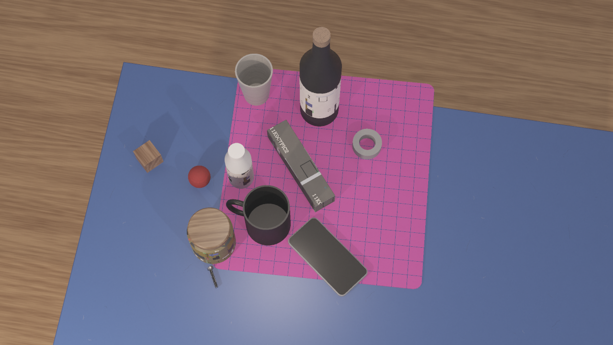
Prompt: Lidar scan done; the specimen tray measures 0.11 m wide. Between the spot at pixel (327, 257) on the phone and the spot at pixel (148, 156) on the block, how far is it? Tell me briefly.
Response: 0.39 m or so.

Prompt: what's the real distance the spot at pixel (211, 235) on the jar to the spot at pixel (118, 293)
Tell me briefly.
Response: About 0.22 m.

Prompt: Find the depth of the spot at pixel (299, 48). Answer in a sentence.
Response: The depth is 2.68 m.

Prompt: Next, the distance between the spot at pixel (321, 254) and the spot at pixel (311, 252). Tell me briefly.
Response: roughly 0.02 m

